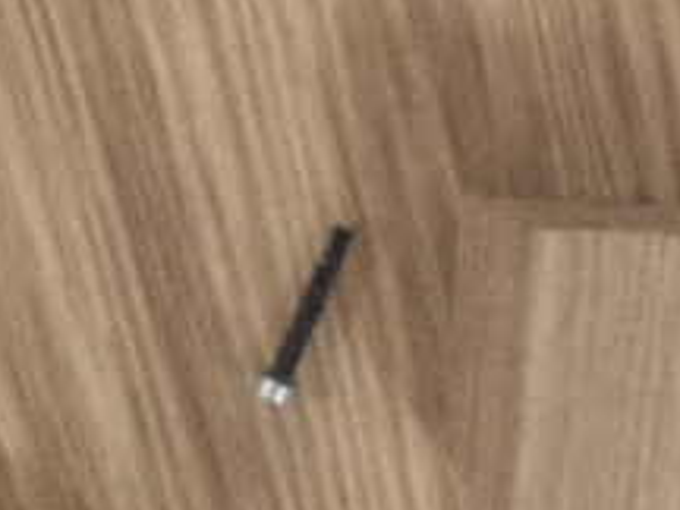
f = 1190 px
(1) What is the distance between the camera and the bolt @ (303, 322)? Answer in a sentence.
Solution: The distance between the lens and the bolt @ (303, 322) is 10.1 in.
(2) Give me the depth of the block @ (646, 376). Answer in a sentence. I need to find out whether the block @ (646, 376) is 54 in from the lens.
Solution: The block @ (646, 376) is at a depth of 8.4 in.
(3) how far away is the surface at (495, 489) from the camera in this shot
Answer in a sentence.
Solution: Measured from the camera, the surface at (495, 489) is 8.8 in away.
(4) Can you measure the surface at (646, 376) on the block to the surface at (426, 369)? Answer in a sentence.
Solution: The Euclidean distance from the surface at (646, 376) on the block to the surface at (426, 369) measures 2.6 in.
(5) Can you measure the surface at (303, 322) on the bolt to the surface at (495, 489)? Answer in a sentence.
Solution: Going straight from the surface at (303, 322) on the bolt to the surface at (495, 489) covers 2.3 in.
